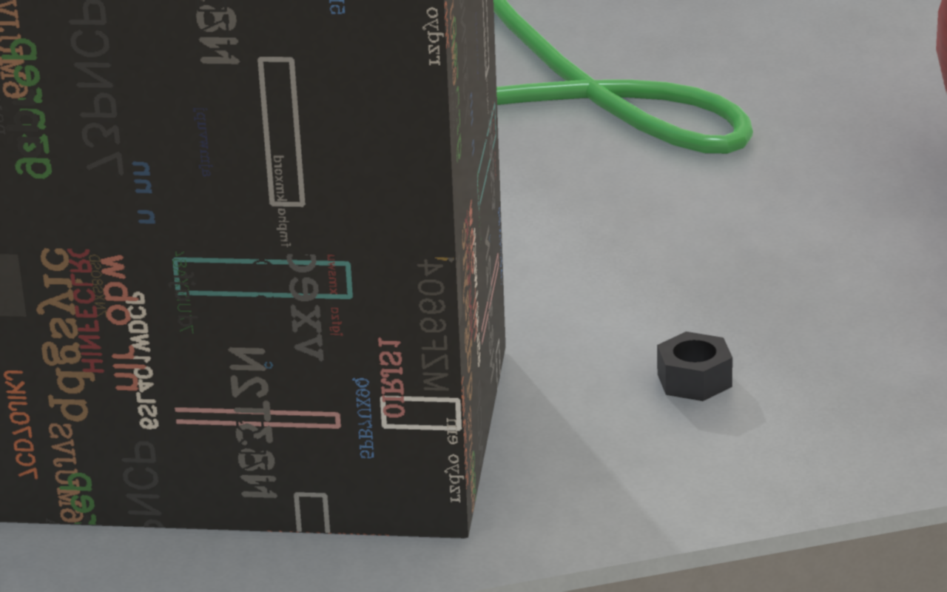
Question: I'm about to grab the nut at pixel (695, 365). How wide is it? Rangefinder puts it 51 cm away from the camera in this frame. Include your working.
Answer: Depth = 51.0 cm (given)
Opposite edges: (657, 366), (732, 366)
Size in the image = 732 − 657 = 75 px
Focal length ≈ 2740 px
Real size = depth × size in the image ÷ focal length = 51.0 × 75 ÷ 2740 = 1.4 cm
